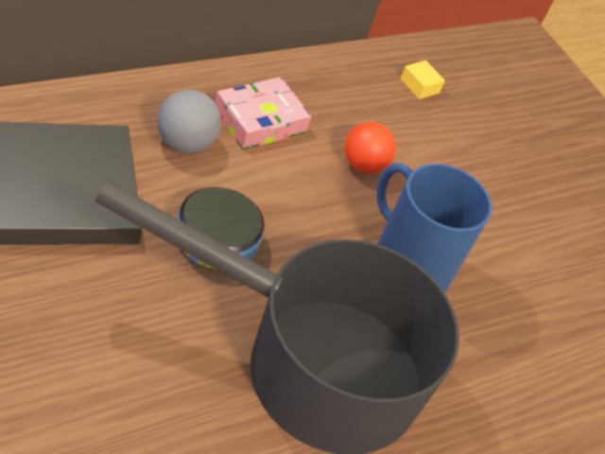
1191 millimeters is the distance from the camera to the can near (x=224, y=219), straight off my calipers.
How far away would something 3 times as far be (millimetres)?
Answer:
That would be 3573 millimeters.
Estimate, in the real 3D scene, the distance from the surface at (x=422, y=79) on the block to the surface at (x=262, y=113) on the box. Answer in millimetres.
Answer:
286 millimeters
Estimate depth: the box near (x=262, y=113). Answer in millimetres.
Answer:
The camera is 1345 millimeters from the box near (x=262, y=113).
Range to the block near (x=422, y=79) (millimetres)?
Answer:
The depth is 1493 millimeters.
